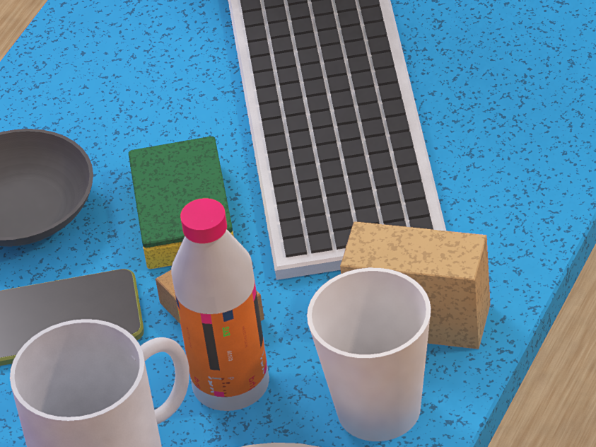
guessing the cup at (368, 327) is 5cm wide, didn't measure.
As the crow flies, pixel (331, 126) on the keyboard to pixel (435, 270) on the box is 24cm.
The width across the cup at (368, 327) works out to 7cm.
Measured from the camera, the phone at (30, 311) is 189cm away.
